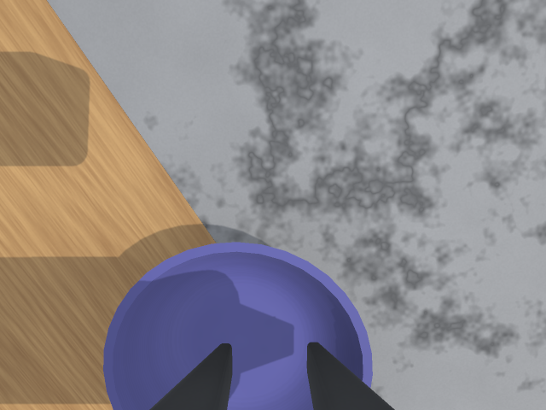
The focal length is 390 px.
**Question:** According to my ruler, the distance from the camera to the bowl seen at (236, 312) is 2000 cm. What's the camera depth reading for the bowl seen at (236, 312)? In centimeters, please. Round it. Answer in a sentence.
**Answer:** About 14 cm, going by the photo. Is 2000 cm a typo?

